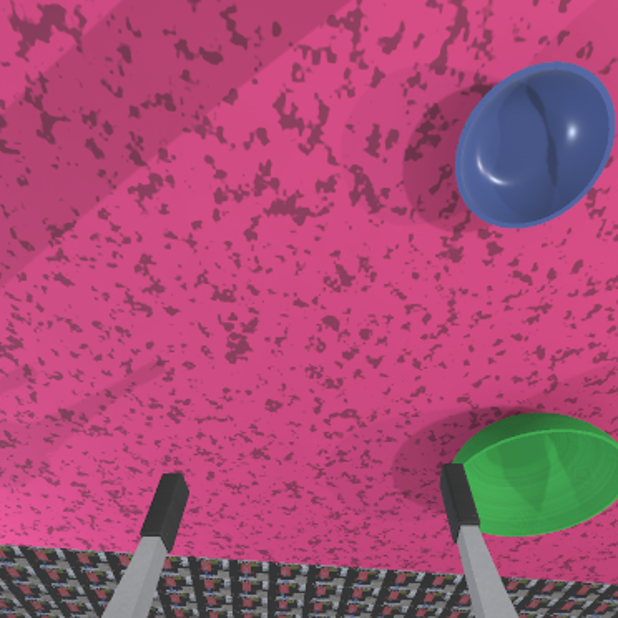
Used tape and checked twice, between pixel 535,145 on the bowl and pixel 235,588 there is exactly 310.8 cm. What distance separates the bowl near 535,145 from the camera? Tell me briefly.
That's 27.1 cm.
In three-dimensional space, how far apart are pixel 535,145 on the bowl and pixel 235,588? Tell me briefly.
It's 310.8 cm, as stated.
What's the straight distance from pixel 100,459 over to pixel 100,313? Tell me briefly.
I get 19.7 cm.
